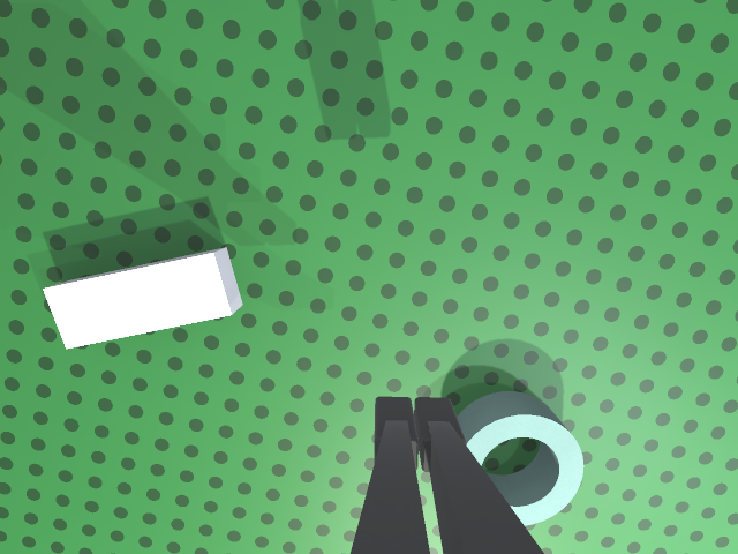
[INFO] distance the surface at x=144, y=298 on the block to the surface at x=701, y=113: 22.2 cm
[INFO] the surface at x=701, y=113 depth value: 15.5 cm
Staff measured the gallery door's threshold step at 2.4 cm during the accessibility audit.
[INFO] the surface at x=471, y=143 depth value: 15.6 cm
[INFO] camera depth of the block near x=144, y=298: 15.4 cm
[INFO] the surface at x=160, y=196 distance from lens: 16 cm
